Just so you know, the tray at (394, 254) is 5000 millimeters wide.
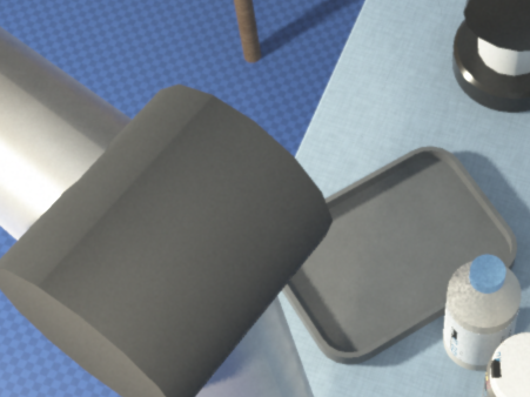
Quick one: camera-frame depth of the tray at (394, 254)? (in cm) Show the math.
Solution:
5000 millimeters can't be right, so I'll go by the picture.
Real span ≈ 21.8 cm
Opposite edges: (297, 312), (482, 193)
Span in the image = √((482 - 297)² + (312 - 193)²) = 220 px
Focal length ≈ 1280 px
Depth = focal length × real span / span in the image = 1280 × 21.8 / 220 = 126.8 cm
